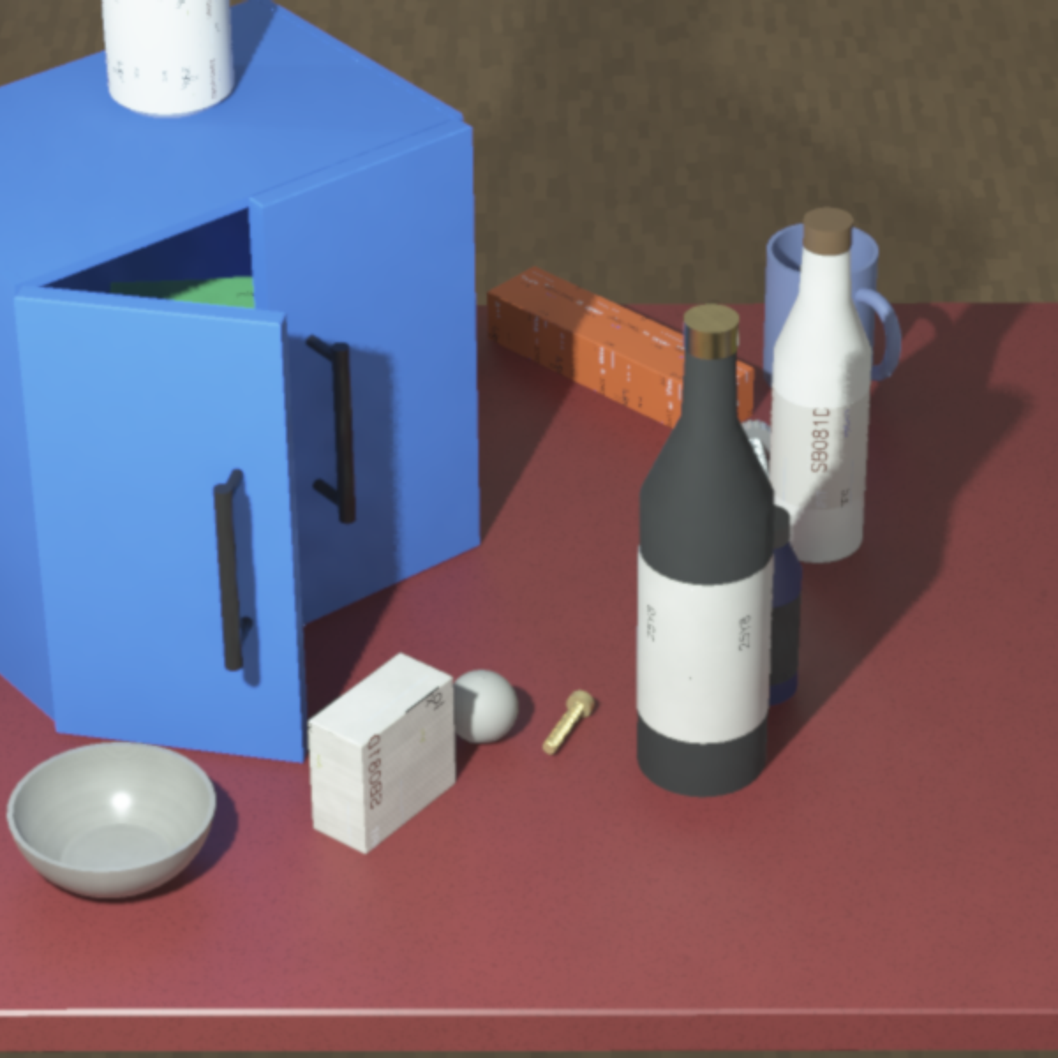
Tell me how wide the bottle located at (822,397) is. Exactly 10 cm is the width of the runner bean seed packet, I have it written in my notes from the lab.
6 cm.
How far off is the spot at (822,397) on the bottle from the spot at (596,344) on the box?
26 cm.
